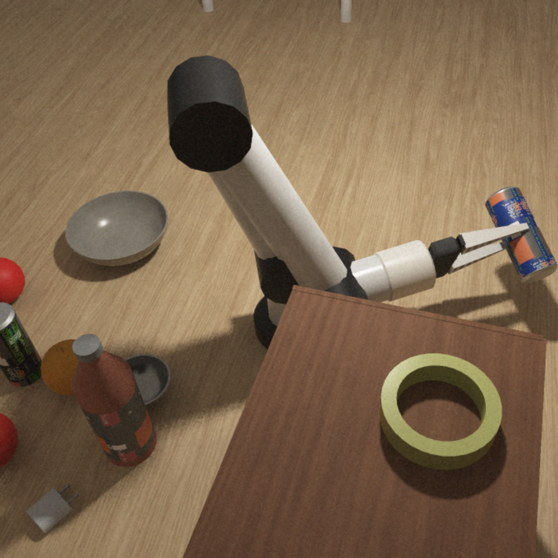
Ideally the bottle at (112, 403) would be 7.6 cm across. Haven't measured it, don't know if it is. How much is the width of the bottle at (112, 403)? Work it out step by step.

Distance from the camera ≈ 75.2 cm
Edge pixels: (84, 412), (137, 386)
Size in the image = sqrt((137 - 84)^2 + (412 - 386)^2) = 59 px
Focal length ≈ 640 px
Actual size = distance from the camera * size in the image / focal length = 75.2 * 59 / 640 = 6.9 cm
